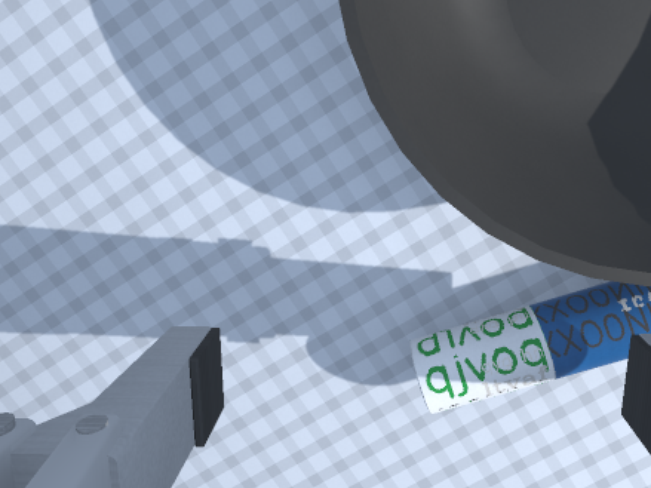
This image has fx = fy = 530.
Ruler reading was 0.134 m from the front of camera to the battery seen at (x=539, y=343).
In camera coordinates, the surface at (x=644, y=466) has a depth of 0.161 m.
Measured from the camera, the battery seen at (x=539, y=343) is 0.134 m away.
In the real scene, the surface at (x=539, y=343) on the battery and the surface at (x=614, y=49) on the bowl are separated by 0.079 m, point to point.
